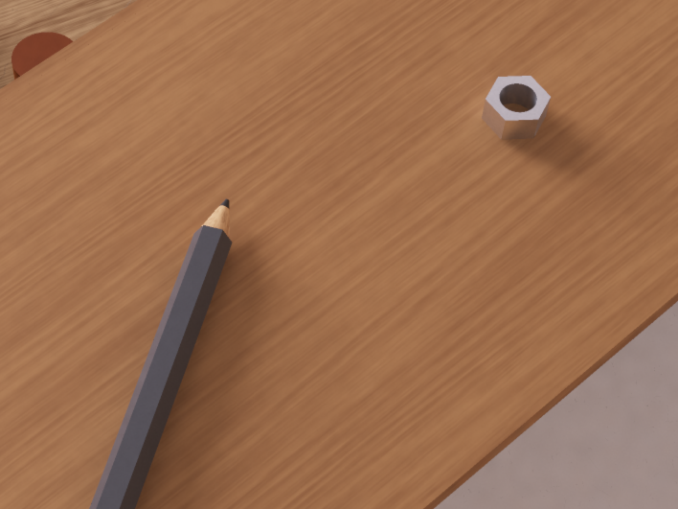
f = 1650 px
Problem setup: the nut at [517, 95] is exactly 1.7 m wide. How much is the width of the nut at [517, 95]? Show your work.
1.7 m can't be right, so I'll go by the picture.
Depth ≈ 46.2 cm
Endpoints: (489, 93), (542, 122)
Apparent size = sqrt((542 - 489)^2 + (122 - 93)^2) = 60 px
True size = depth * apparent size / focal length = 46.2 * 60 / 1650 = 1.7 cm
